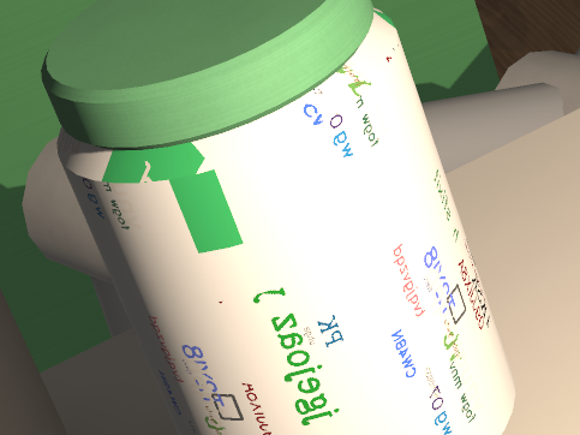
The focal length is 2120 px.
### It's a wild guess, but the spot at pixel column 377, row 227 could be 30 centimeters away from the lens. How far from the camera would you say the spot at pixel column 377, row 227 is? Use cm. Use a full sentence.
The range from the camera to the spot at pixel column 377, row 227 is 46.4 centimeters.

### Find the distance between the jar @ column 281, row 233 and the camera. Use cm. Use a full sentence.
Relative to the camera, the jar @ column 281, row 233 sits at a depth of 45.4 centimeters.

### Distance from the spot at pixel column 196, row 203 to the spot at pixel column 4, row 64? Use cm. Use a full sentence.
The segment joining the spot at pixel column 4, row 64 and the spot at pixel column 196, row 203 has a length of 102.8 centimeters.

